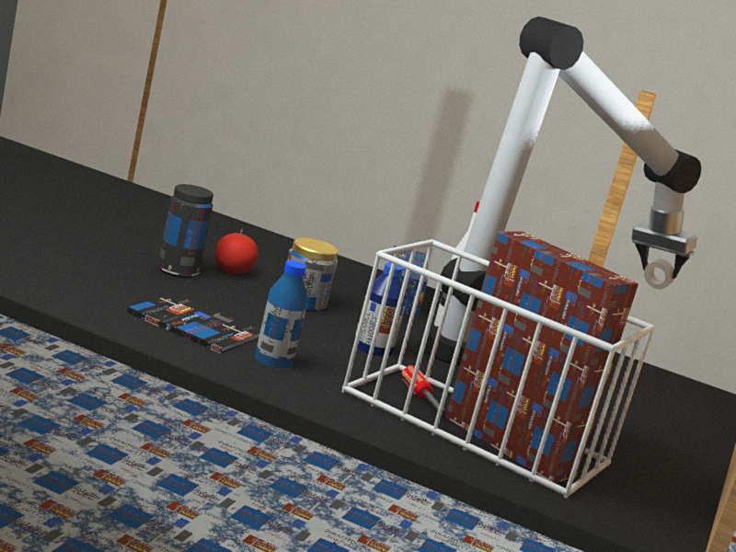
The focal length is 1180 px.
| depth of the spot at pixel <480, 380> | 5.4 ft |
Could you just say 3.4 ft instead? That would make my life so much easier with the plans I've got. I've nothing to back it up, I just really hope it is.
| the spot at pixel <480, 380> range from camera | 5.4 ft |
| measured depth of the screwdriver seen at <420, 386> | 5.7 ft |
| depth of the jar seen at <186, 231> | 6.5 ft |
